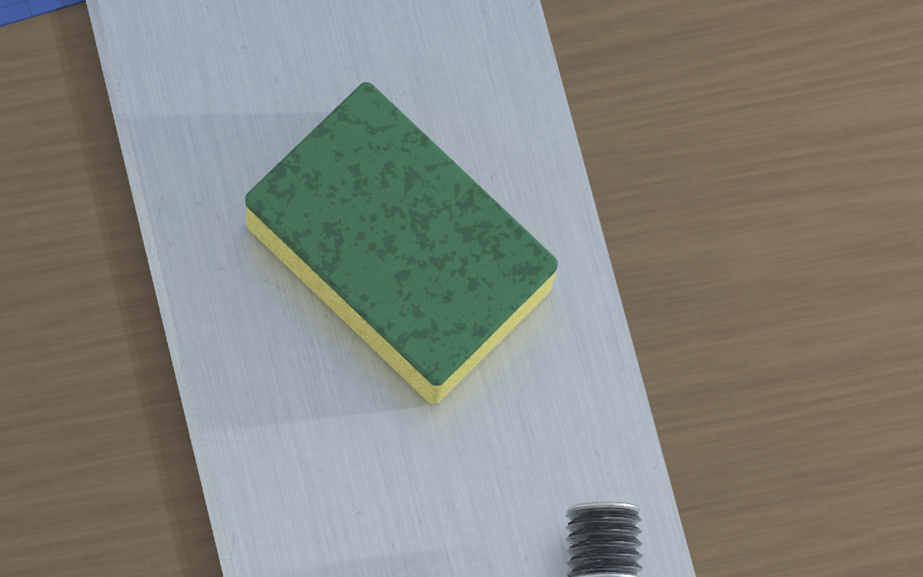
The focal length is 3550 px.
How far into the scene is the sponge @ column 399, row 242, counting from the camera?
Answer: 121 cm
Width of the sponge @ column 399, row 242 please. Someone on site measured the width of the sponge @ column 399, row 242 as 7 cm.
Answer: 7 cm
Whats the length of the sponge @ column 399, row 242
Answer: 10 cm
